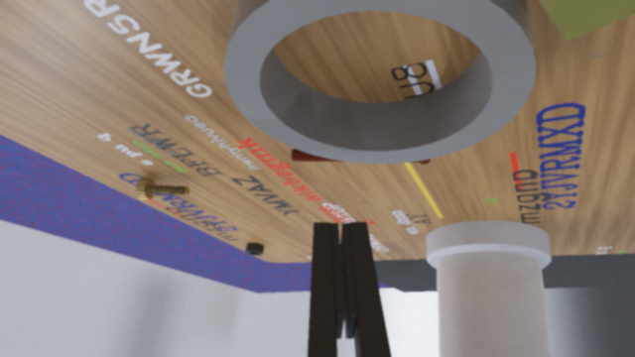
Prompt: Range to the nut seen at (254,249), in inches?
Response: 16.3 inches

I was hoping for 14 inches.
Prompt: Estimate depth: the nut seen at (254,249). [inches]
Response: 16.3 inches

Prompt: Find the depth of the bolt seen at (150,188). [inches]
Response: 11.4 inches

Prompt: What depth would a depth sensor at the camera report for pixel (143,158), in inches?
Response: 10.4 inches

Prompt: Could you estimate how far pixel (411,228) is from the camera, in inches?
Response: 13.3 inches

